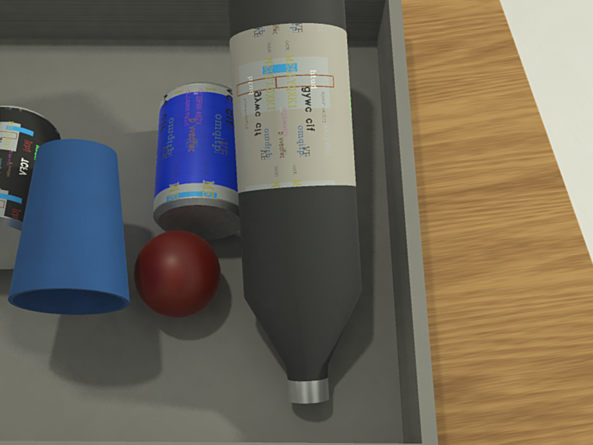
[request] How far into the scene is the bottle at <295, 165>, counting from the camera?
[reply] 61.3 cm
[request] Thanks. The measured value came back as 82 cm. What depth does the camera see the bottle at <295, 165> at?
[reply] 82 cm
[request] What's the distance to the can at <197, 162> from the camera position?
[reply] 88.9 cm
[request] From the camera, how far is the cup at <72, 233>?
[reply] 77.5 cm
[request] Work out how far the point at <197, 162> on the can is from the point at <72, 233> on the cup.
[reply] 16.7 cm
